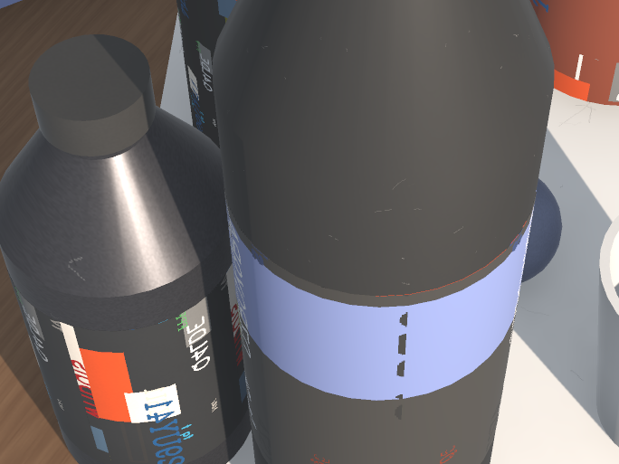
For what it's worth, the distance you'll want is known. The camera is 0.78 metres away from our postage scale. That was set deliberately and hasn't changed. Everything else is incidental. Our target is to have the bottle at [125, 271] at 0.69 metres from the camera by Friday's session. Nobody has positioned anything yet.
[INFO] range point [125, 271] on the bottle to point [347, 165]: 0.1 metres
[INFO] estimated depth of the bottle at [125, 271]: 0.36 metres
